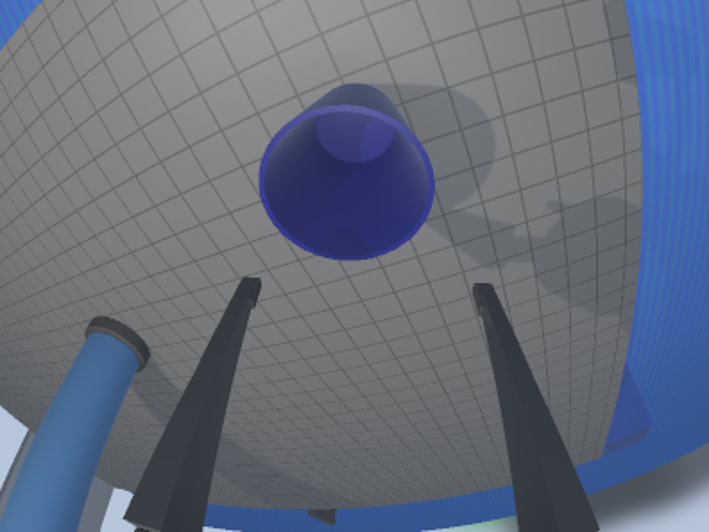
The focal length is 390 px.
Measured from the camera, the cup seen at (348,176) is 10 in away.
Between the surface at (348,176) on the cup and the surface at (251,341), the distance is 9 in.
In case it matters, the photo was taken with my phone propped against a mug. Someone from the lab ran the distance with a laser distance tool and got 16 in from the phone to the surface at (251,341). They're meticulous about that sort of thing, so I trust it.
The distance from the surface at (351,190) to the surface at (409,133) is 3 in.
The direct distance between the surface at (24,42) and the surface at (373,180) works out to 12 in.
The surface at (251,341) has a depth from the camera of 16 in.
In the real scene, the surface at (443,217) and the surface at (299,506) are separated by 34 in, point to point.
